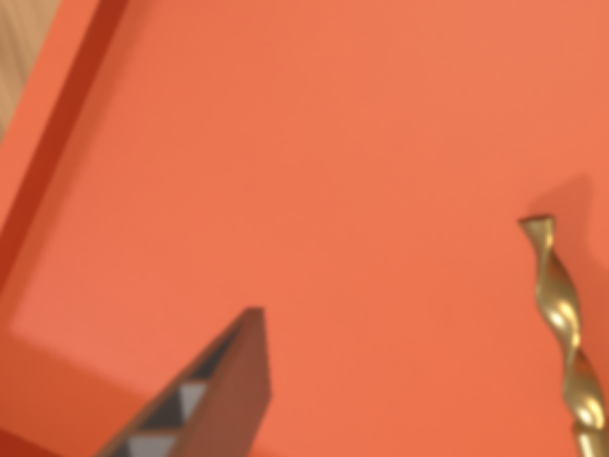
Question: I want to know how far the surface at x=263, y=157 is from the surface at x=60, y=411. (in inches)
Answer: 2.8 inches

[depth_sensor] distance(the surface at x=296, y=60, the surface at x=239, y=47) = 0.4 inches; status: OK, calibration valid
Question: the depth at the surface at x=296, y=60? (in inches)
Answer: 7.4 inches

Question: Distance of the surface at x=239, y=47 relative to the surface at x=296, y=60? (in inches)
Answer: 0.4 inches

